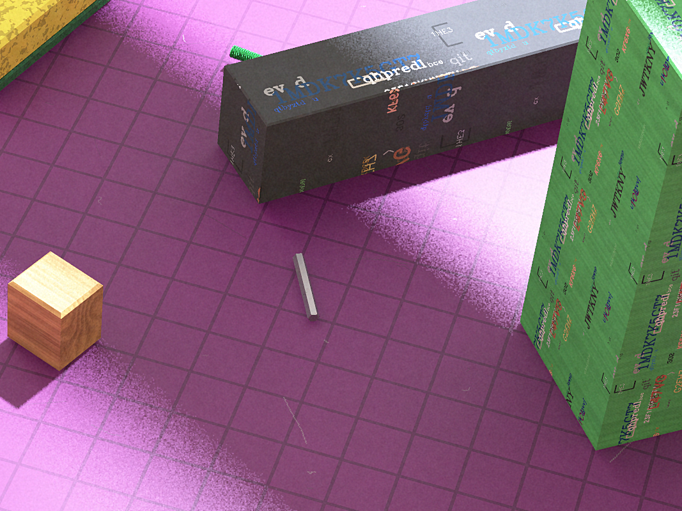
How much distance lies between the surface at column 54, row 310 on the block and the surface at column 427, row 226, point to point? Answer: roughly 7.1 inches
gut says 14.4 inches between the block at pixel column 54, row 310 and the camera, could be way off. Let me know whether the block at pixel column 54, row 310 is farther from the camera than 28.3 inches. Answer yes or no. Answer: yes
